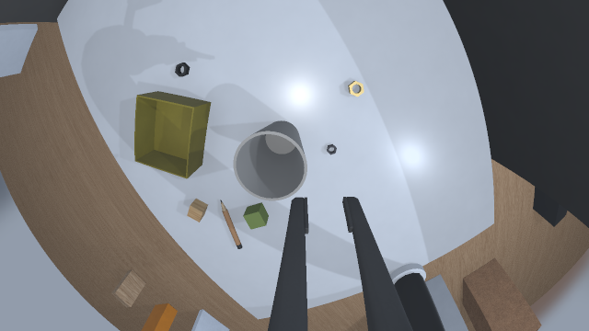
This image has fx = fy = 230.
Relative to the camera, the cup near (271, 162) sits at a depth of 30.5 cm.
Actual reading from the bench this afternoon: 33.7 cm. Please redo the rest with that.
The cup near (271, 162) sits 33.7 cm from the camera.
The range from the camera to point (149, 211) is 139.3 cm.
